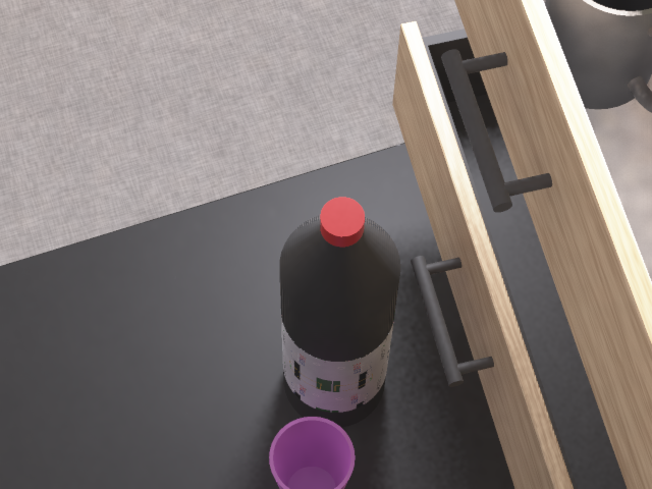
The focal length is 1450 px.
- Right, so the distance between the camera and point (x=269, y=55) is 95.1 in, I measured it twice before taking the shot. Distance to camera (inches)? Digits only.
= 95.1
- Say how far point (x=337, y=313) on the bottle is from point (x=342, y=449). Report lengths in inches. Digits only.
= 6.9
